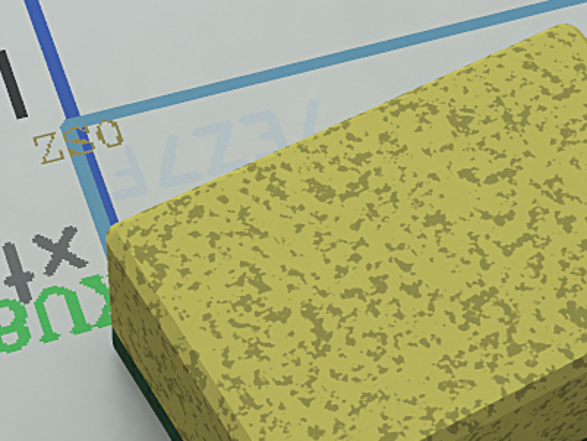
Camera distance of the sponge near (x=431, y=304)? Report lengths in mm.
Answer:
347
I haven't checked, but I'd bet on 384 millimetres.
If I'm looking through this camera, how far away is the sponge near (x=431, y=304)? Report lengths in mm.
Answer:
347
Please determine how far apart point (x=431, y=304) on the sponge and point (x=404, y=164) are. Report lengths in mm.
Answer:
29
